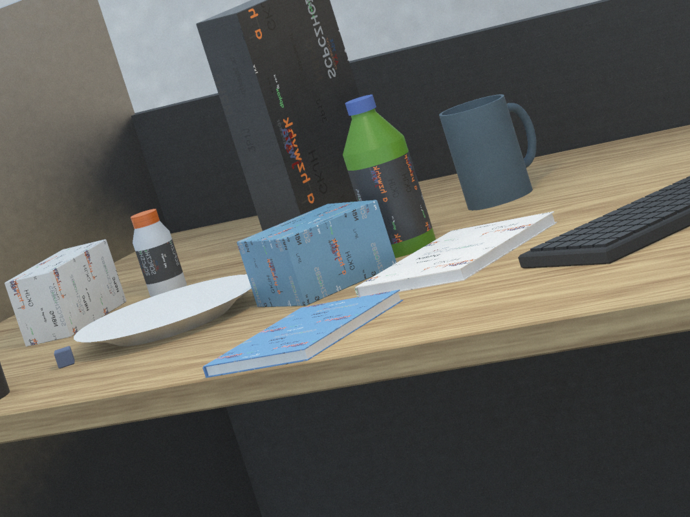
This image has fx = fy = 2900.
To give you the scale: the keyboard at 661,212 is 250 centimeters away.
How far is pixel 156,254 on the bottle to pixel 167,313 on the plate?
15 centimeters.
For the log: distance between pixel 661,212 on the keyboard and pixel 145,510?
99 centimeters.
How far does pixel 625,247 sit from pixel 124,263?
98 centimeters.
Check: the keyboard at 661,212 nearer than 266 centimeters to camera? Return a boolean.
True
